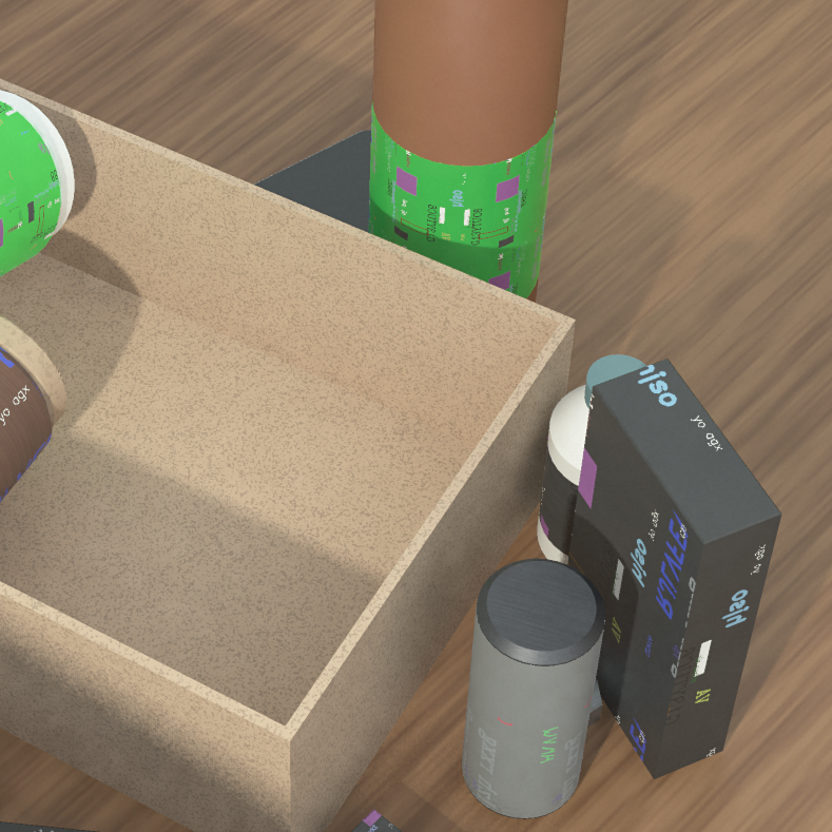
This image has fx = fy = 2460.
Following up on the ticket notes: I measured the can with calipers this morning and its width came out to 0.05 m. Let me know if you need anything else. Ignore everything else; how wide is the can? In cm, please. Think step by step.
Actual size = 5.0 cm (from the question)
No estimate is needed, so the answer is 5.0 cm.
